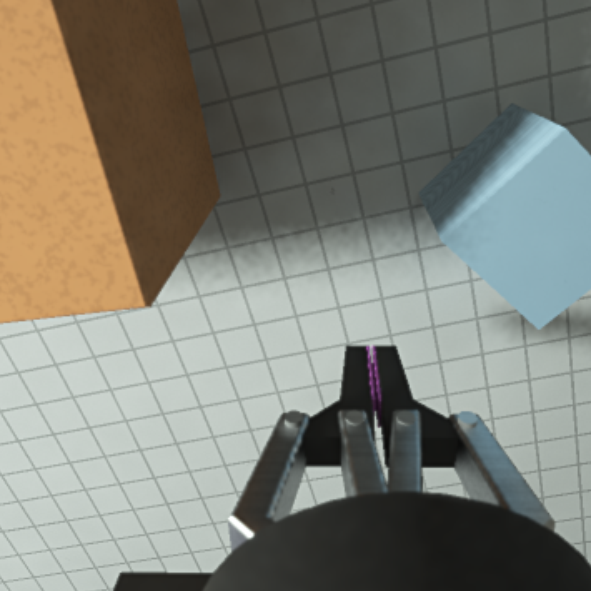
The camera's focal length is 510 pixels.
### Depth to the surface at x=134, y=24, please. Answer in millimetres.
112

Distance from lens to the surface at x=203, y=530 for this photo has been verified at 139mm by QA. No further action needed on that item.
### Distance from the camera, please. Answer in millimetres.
139

